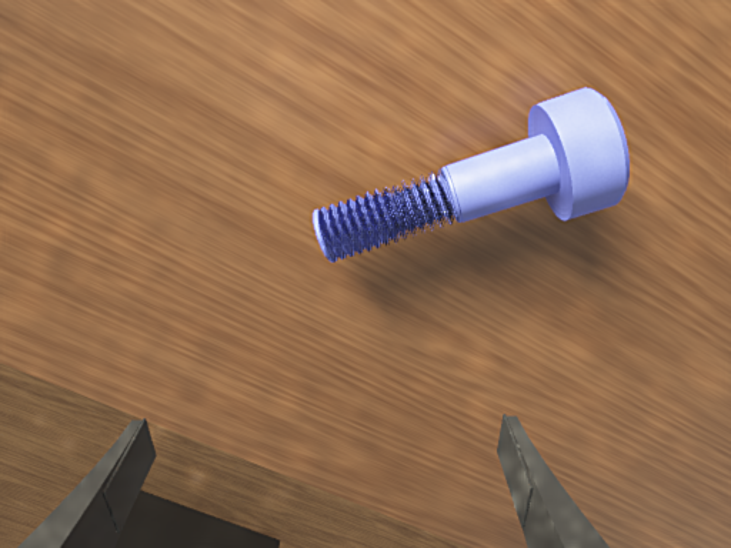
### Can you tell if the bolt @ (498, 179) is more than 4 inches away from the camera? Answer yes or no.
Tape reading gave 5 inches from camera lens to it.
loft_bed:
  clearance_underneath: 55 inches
yes

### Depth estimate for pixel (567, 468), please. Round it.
about 8 inches

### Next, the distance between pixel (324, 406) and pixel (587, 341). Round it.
about 4 inches

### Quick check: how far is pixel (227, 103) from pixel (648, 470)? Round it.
about 9 inches

